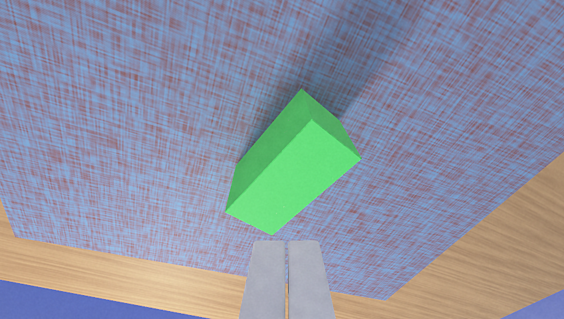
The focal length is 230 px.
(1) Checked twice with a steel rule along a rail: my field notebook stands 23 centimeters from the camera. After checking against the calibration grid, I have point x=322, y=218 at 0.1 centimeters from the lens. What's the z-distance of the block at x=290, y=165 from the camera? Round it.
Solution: 14 centimeters
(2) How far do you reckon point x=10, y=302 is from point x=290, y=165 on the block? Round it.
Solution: 270 centimeters
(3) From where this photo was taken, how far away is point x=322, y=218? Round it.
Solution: Roughly 25 centimeters. The 0.1 centimeters figure must have the wrong number or unit.
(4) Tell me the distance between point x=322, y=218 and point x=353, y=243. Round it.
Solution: 6 centimeters
